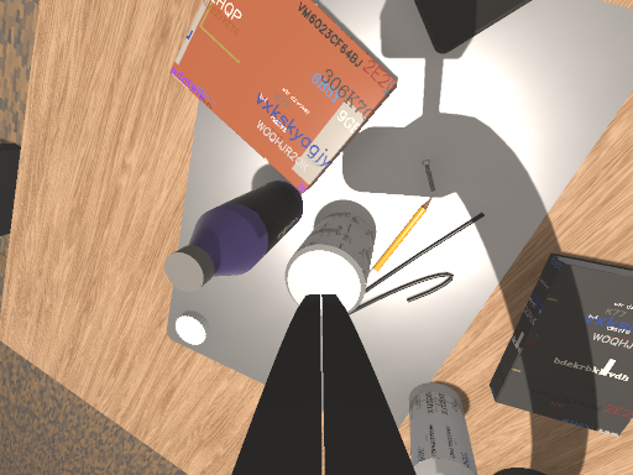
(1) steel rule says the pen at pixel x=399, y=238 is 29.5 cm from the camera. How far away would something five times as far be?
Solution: 147.5 cm.
